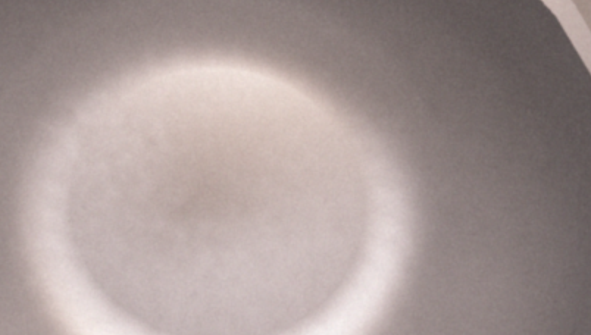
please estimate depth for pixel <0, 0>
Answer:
151 mm
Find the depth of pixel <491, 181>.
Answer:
168 mm
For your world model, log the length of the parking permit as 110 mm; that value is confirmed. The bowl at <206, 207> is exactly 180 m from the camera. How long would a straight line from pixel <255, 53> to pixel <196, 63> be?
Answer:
11 mm
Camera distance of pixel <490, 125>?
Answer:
162 mm
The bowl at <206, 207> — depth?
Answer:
Roughly 178 mm. The 180 m figure must have the wrong number or unit.
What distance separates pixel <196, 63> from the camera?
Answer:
168 mm
